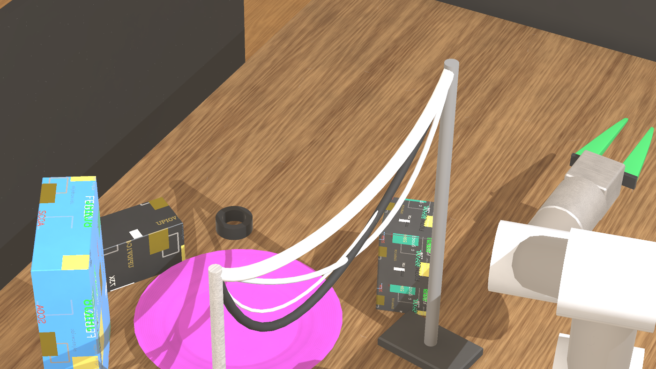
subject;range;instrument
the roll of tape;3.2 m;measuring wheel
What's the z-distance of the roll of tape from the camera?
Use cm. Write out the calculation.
Distance from the camera ≈ 320.0 cm (your figure)
So the depth is 320.0 cm.
